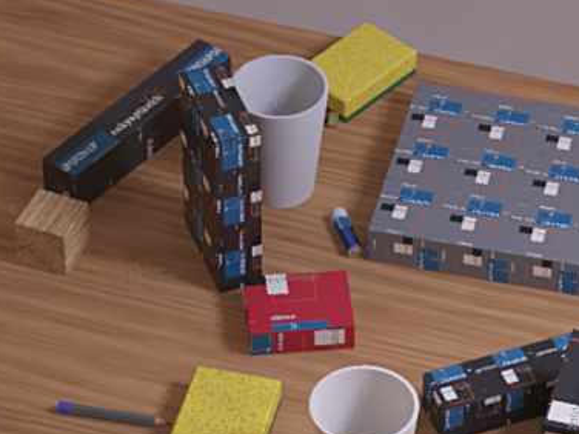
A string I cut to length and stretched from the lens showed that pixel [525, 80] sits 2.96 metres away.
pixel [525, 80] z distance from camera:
2.96 metres.
